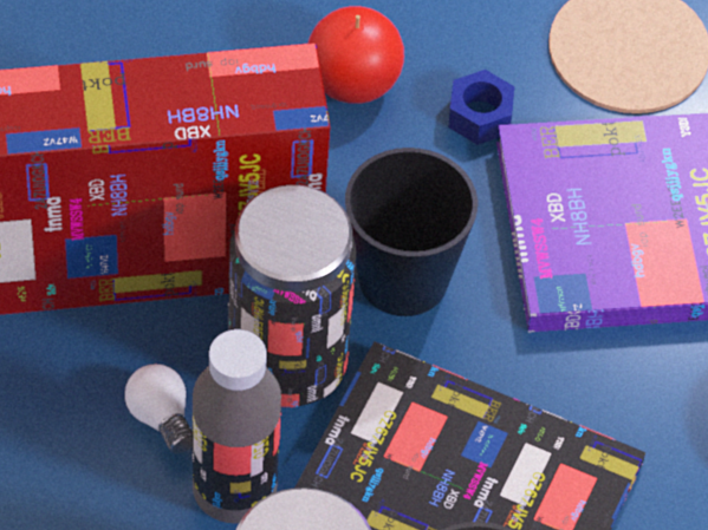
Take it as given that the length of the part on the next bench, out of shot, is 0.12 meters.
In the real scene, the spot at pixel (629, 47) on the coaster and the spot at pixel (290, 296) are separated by 0.36 meters, point to point.
